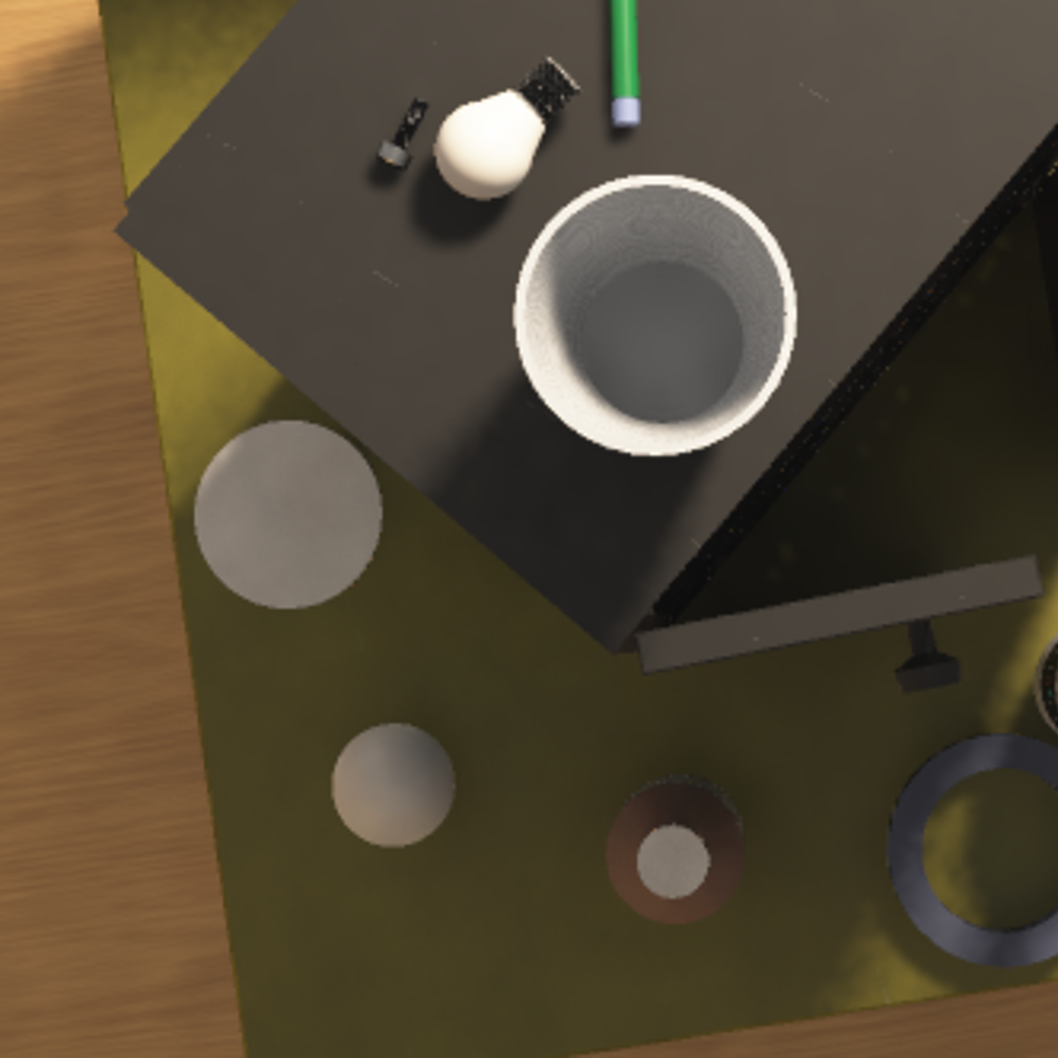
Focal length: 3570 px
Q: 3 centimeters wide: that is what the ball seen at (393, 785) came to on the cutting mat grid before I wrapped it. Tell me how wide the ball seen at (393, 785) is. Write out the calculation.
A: True span ≈ 3.0 cm, as given
There's nothing to calculate: the width is 3.0 cm.
